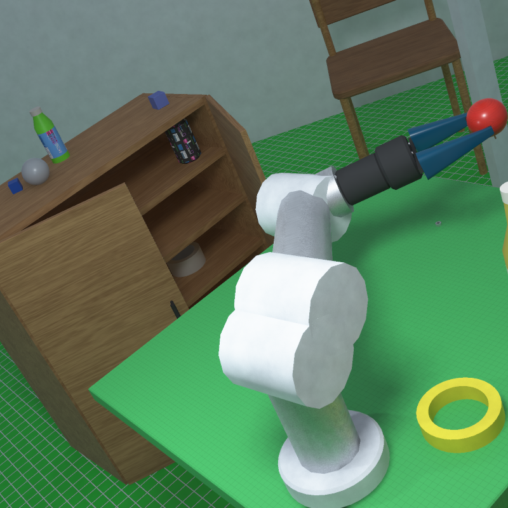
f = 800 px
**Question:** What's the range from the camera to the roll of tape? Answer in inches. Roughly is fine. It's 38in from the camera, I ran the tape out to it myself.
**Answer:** 38in

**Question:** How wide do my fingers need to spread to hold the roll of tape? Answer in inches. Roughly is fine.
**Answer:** 4in

